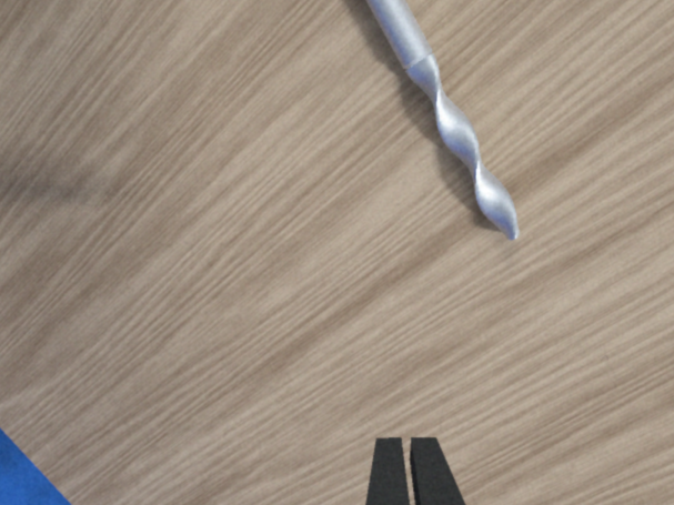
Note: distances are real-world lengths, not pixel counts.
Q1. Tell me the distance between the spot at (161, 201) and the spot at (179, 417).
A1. It's about 0.092 meters.

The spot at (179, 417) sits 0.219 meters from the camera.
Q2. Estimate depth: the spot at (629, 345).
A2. That's 0.164 meters.

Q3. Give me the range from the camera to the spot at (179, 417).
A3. 0.219 meters from the camera.

